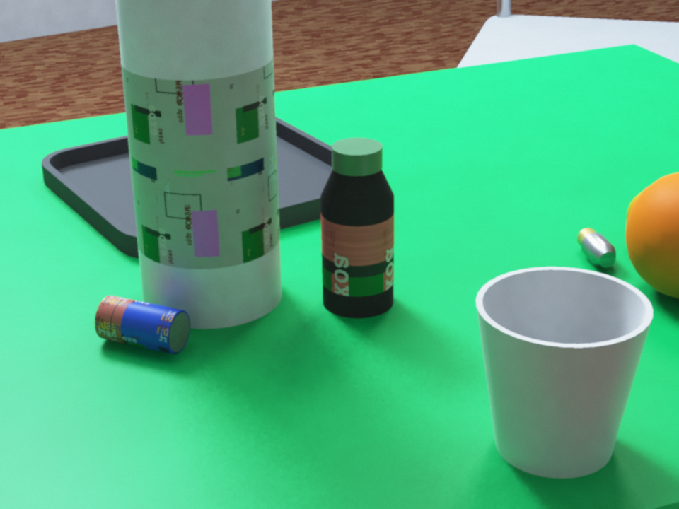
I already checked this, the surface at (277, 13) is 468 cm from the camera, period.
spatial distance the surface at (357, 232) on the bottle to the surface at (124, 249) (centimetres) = 21
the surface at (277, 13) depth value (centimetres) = 468
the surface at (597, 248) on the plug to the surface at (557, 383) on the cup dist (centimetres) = 27
